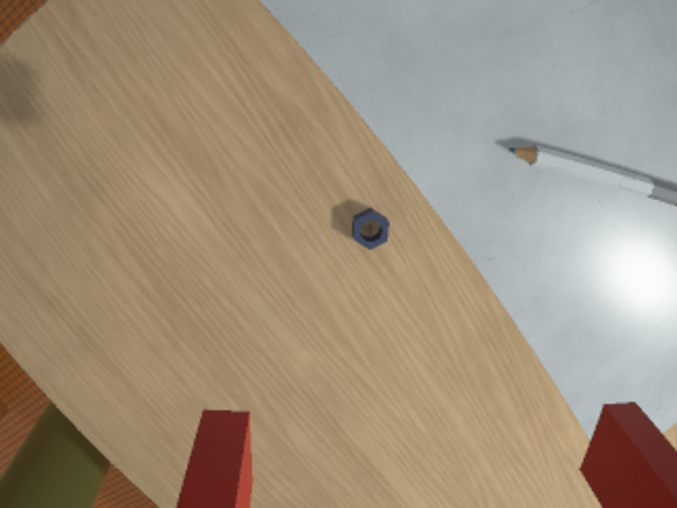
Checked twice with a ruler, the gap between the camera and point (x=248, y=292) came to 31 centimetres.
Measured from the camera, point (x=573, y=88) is 28.1 centimetres away.
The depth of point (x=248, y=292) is 31 centimetres.
